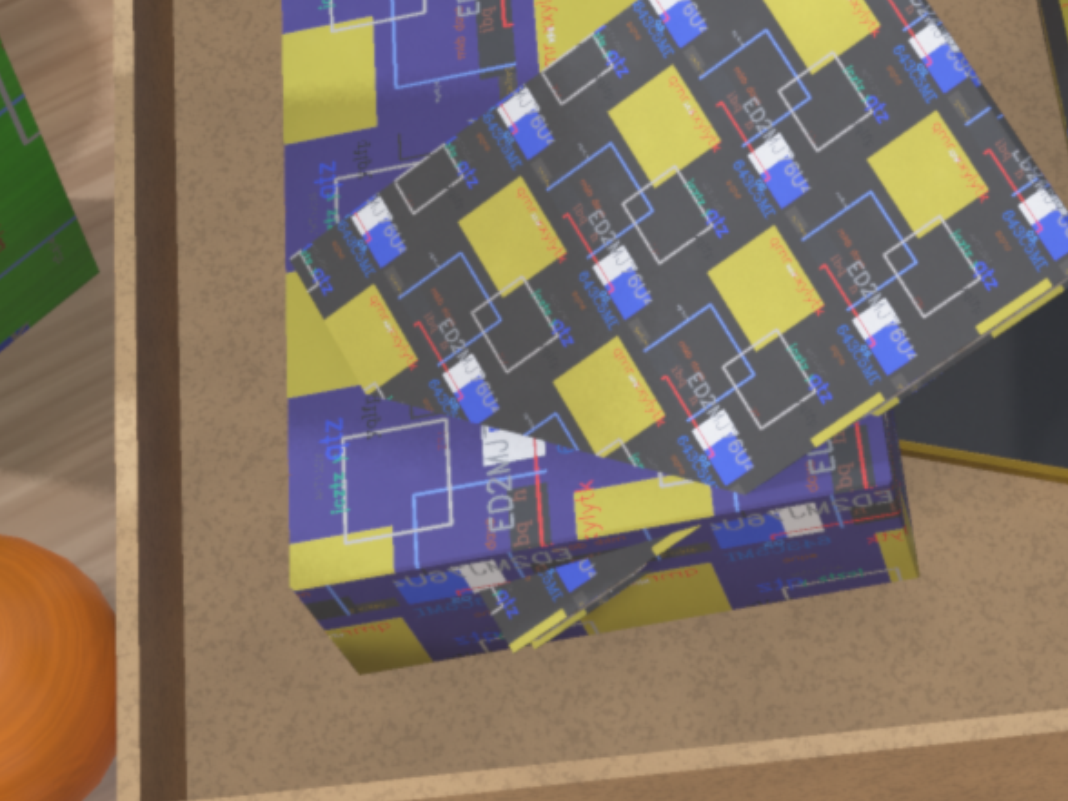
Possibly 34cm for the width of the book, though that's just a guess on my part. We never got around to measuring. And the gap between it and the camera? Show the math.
Actual size ≈ 16.4 cm
Edges: (445, 414), (967, 60)
Size in the image = √((967 − 445)² + (414 − 60)²) = 631 px
Focal length ≈ 2640 px
Distance from the camera = focal length × actual size ÷ size in the image = 2640 × 16.4 ÷ 631 = 68.6 cm
